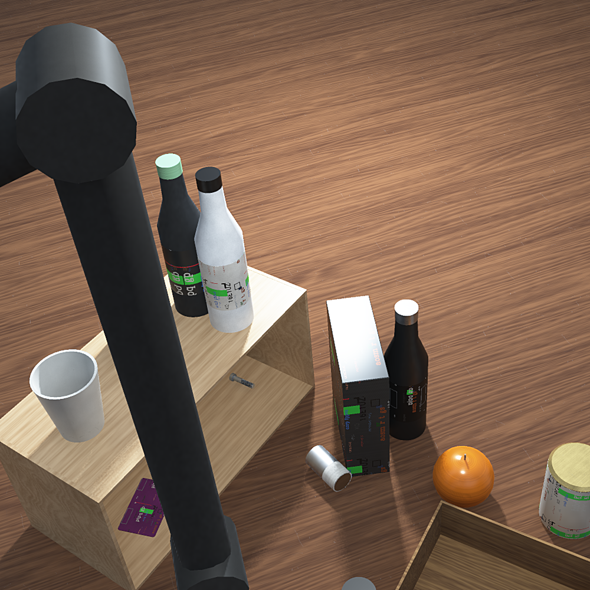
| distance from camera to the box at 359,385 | 1.092 metres |
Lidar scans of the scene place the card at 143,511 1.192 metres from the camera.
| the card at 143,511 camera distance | 1.192 metres |
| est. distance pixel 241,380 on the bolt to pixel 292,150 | 0.66 metres |
